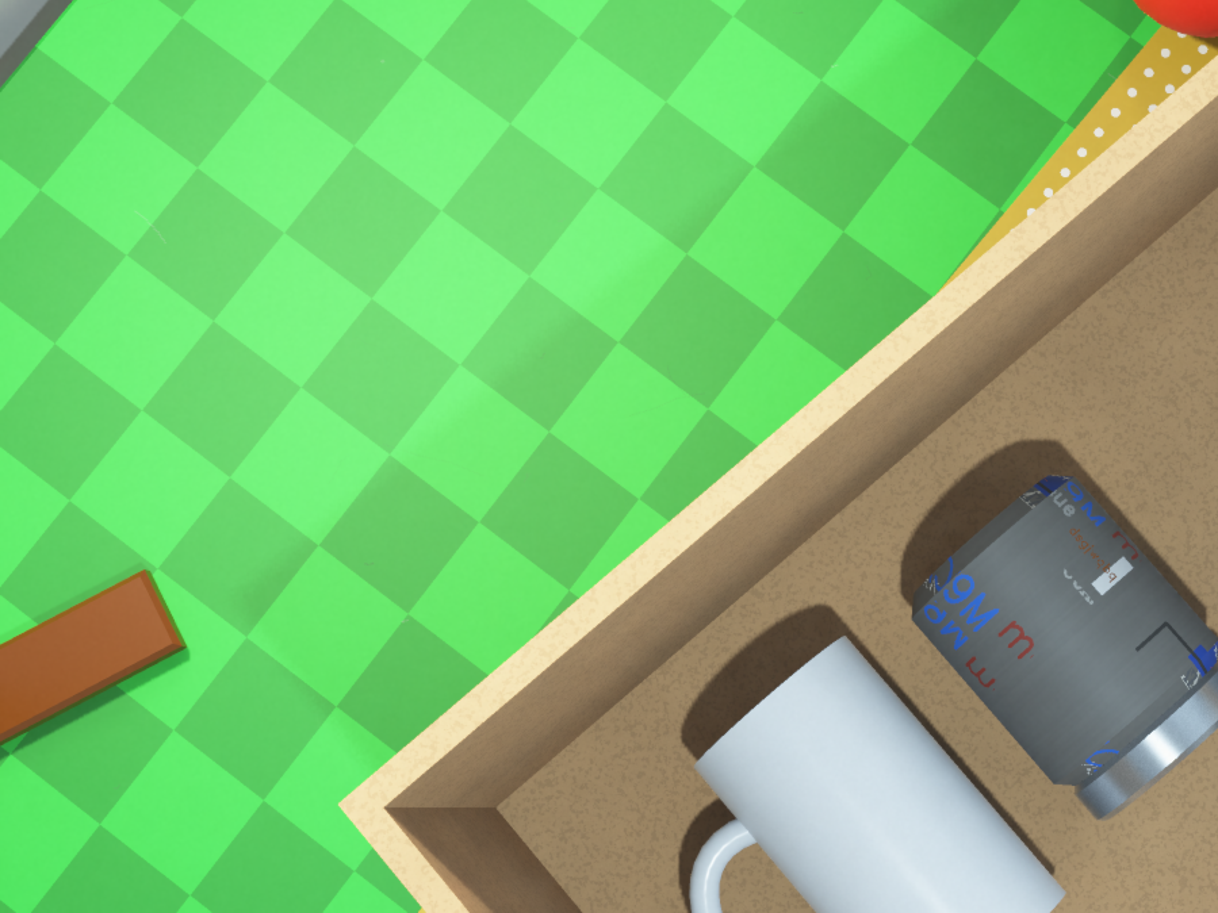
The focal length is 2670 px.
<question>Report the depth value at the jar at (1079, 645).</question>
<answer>0.851 m.</answer>
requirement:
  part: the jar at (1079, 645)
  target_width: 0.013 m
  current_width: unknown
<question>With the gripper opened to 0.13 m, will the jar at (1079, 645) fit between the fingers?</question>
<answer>Yes.</answer>
